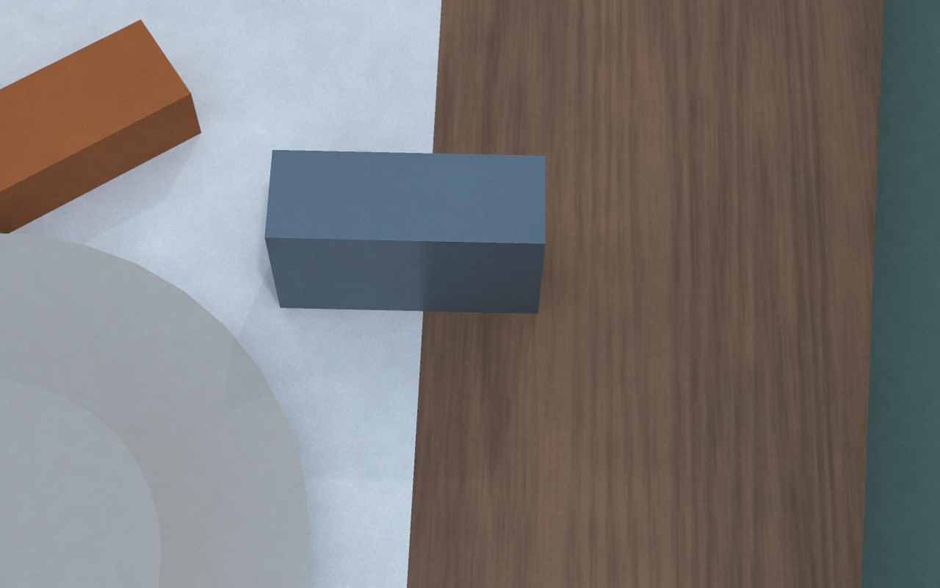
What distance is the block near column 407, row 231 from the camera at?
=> Depth: 50.5 centimetres.
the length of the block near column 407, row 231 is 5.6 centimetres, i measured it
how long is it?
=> It's 5.6 centimetres.
